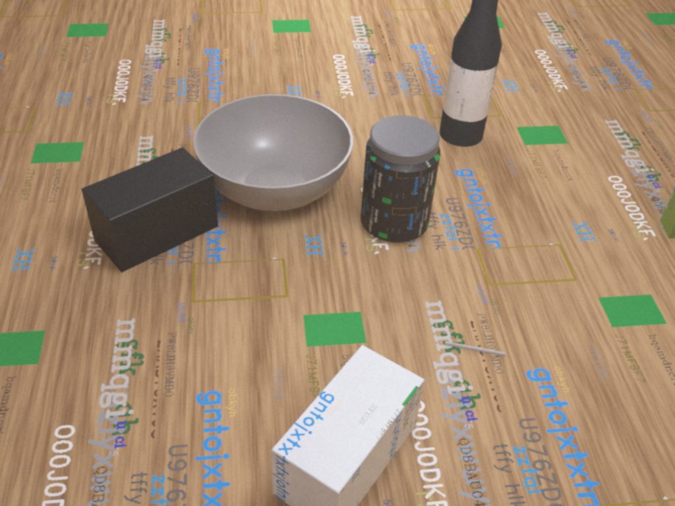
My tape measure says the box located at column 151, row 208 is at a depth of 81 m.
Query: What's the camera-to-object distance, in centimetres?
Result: That 81 m doesn't fit this picture. I'd estimate 81.3 cm.
